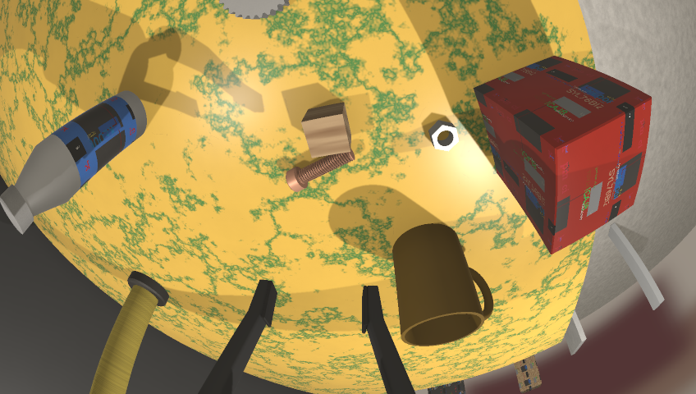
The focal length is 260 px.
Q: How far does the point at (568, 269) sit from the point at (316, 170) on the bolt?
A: About 425 millimetres
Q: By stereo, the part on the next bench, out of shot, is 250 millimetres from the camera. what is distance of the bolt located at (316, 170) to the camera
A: About 188 millimetres
